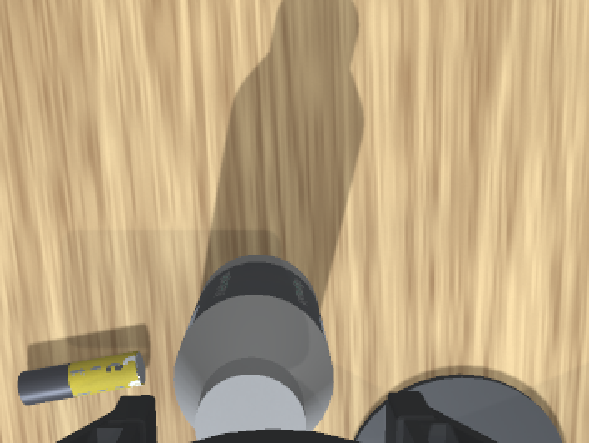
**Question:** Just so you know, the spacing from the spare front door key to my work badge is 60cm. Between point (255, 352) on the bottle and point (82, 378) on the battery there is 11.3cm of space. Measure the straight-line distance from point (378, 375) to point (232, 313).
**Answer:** I get 10.9cm.

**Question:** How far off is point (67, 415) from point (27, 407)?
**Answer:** Straight line: 1.7cm.

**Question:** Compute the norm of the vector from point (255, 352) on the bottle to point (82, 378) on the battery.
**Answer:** I'll go with the given 11.3cm.

